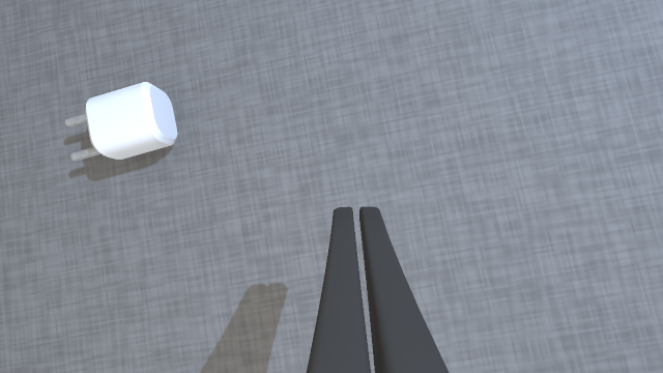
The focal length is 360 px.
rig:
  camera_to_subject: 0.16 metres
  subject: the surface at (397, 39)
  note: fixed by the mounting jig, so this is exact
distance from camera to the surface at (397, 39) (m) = 0.16
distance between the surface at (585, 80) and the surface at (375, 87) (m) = 0.09
